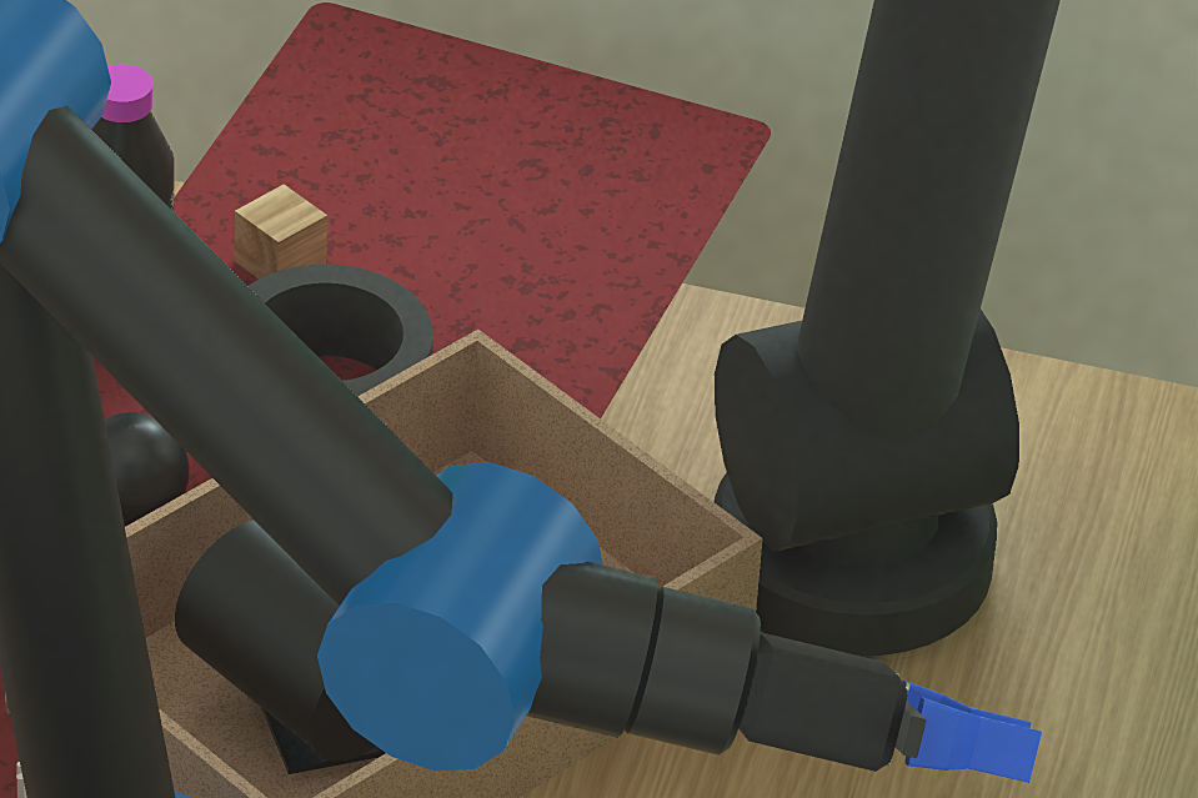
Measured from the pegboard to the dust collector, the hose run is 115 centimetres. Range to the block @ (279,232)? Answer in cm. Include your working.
True span ≈ 4.8 cm
Edge pixels: (236, 240), (326, 219)
Span in the image = √((326 - 236)² + (240 - 219)²) = 92 px
Focal length ≈ 6160 px
Depth = focal length × true span / span in the image = 6160 × 4.8 / 92 = 321.4 cm
